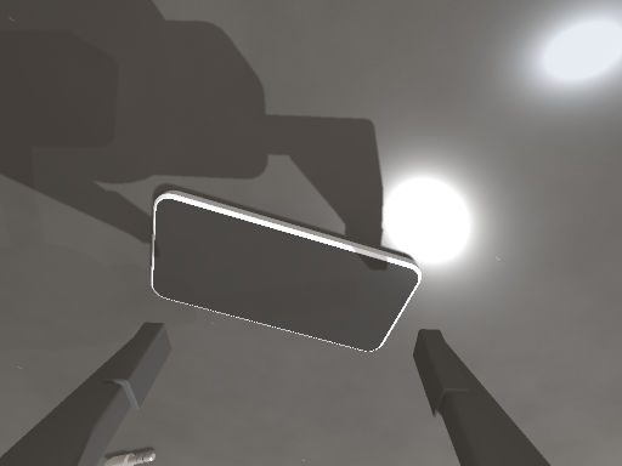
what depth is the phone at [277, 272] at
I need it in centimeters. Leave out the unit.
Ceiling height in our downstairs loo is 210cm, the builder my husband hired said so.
16.3
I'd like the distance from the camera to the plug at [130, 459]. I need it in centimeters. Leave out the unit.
27.9
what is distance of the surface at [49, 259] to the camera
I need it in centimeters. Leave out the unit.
18
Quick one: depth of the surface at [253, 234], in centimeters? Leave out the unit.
15.3
